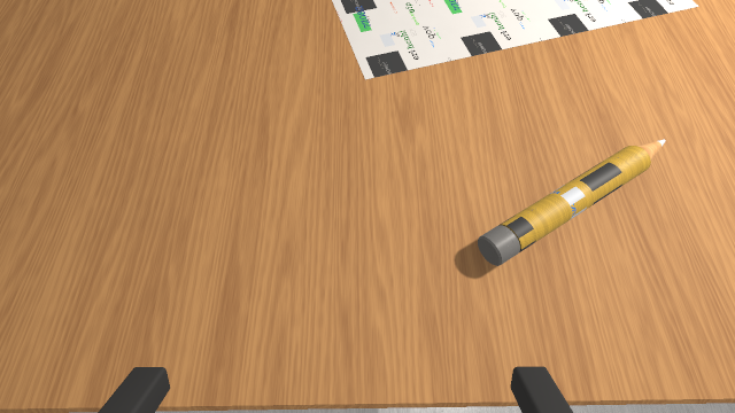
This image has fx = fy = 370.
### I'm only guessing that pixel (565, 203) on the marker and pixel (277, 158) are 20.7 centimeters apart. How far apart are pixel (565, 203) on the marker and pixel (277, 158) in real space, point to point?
Somewhere around 17.3 centimeters.

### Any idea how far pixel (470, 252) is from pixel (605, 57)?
That's roughly 20.1 centimeters.

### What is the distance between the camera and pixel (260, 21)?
Roughly 29.1 centimeters.

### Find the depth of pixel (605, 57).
I'd say 28.5 centimeters.

